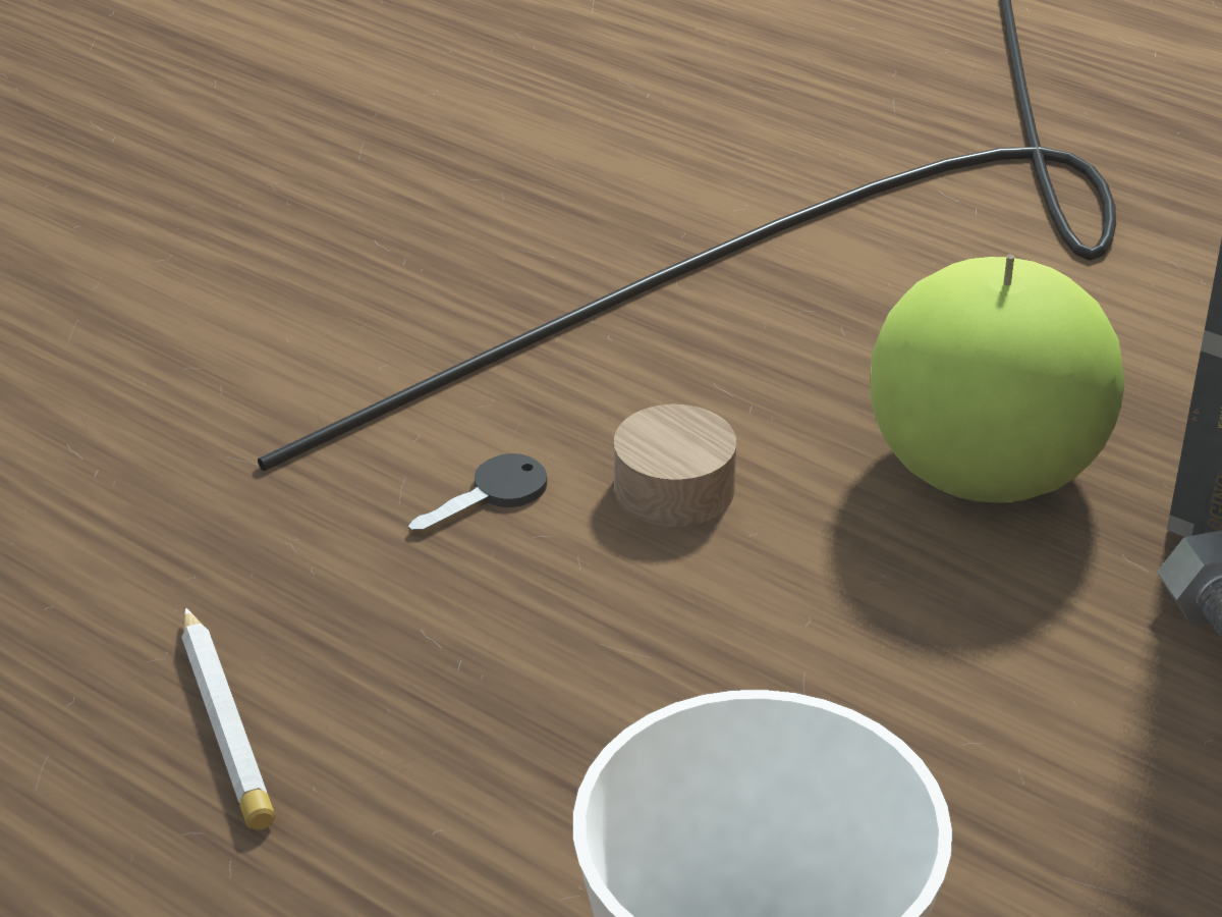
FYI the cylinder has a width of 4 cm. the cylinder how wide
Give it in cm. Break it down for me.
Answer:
Physical size = 4.0 cm (from the question)
So the width is 4.0 cm.
